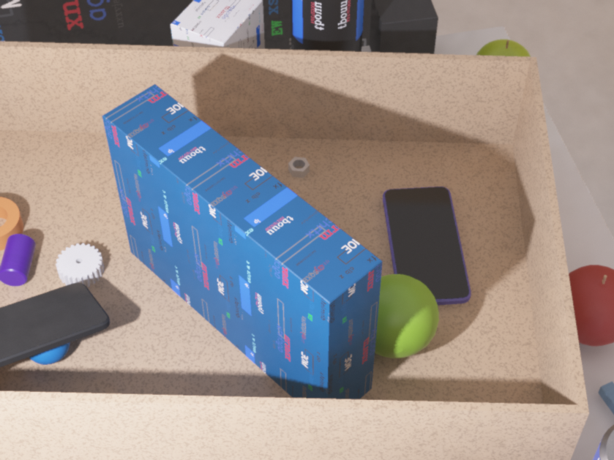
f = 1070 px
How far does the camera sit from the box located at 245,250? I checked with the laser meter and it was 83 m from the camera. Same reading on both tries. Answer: Roughly 83 centimetres. The 83 m figure must have the wrong number or unit.
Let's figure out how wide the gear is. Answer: 4 centimetres
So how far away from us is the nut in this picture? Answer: 111 centimetres
